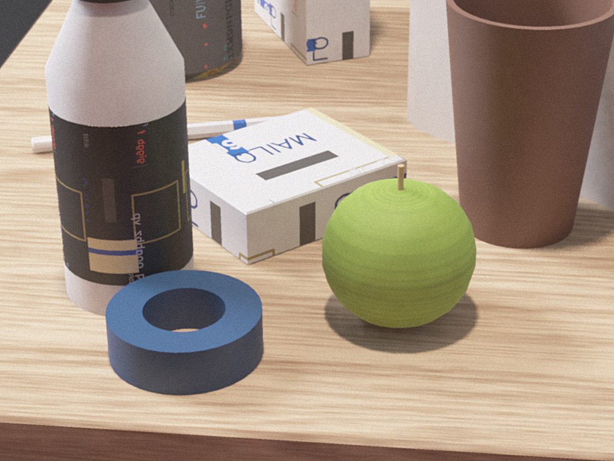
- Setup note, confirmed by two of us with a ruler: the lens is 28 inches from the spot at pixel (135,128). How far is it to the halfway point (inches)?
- 14 inches
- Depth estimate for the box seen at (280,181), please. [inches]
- 32 inches
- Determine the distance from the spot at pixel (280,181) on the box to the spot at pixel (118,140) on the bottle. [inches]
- 5 inches
